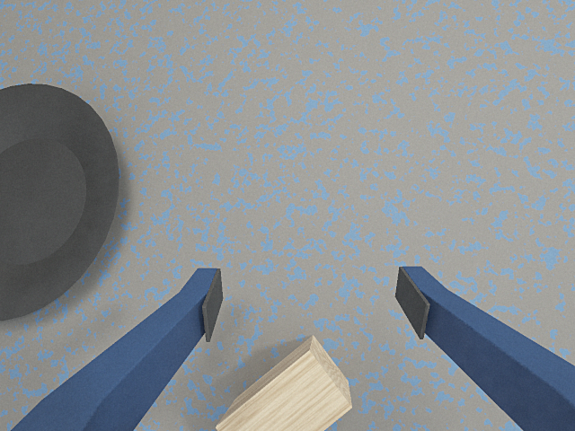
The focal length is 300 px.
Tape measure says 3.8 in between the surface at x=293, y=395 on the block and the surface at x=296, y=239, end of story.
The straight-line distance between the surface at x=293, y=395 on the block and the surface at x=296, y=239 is 3.8 in.
